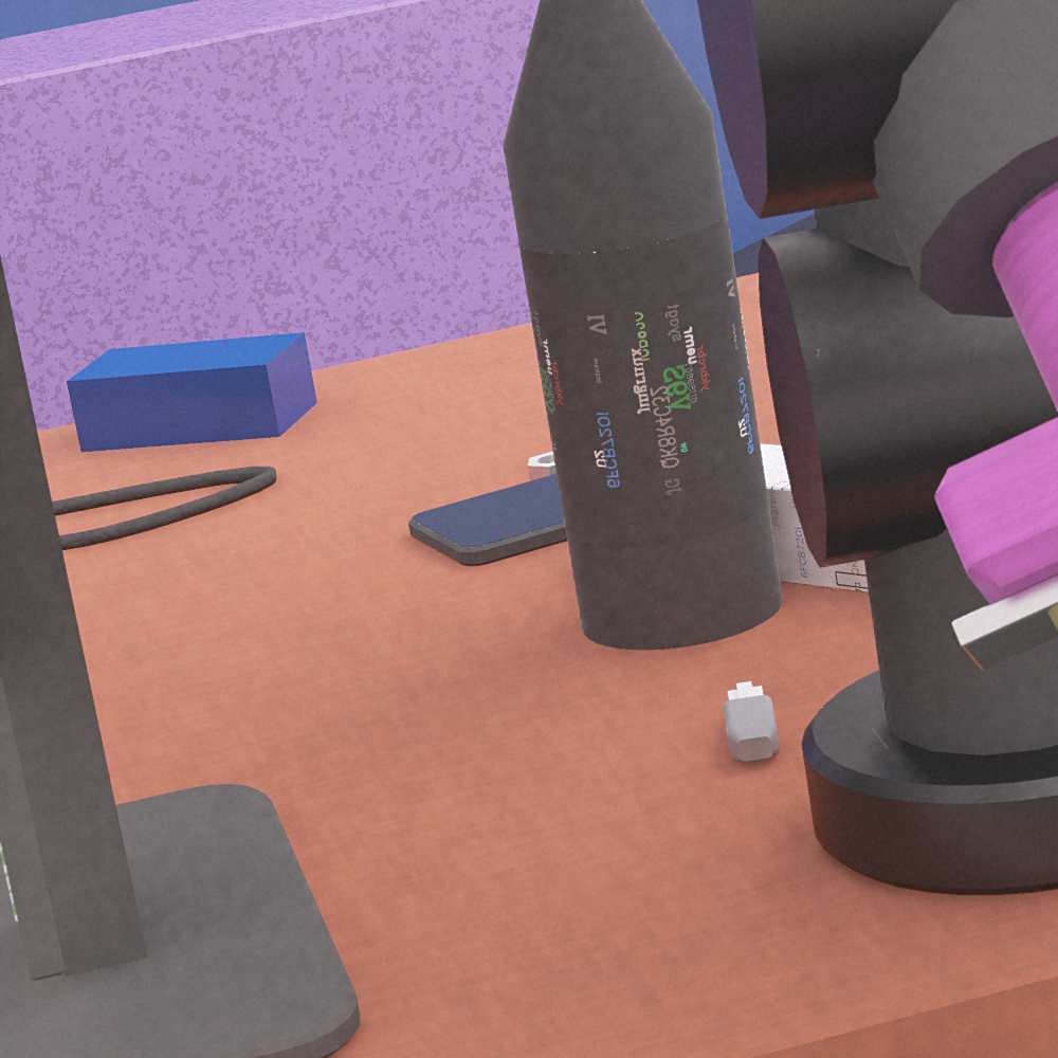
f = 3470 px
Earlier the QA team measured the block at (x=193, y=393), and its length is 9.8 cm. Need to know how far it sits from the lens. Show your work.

True span ≈ 9.8 cm, as given
Endpoints: (70, 403), (313, 382)
Span in the image = sqrt((313 - 70)^2 + (403 - 382)^2) = 244 px
Distance = focal length * true span / span in the image = 3470 * 9.8 / 244 = 139.4 cm
